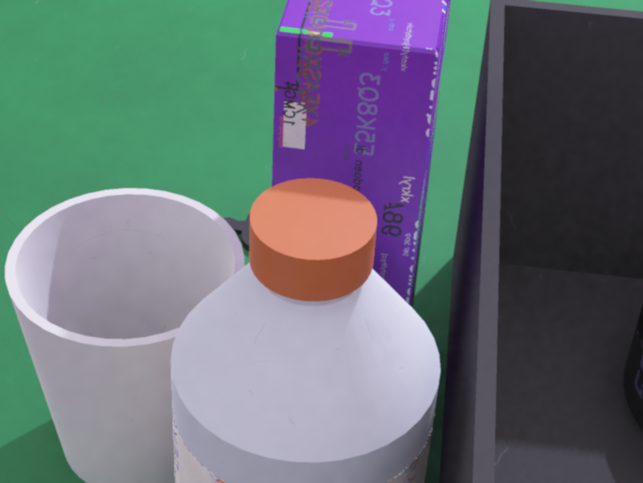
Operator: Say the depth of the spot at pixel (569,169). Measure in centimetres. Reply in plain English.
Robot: The distance between the lens and the spot at pixel (569,169) is 50.1 cm.
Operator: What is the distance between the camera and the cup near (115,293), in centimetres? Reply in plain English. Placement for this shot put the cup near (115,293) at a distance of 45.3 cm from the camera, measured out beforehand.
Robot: The z-distance from the camera to the cup near (115,293) is 45.3 cm.
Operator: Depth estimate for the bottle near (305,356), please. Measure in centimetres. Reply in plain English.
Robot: The depth of the bottle near (305,356) is 31.5 cm.
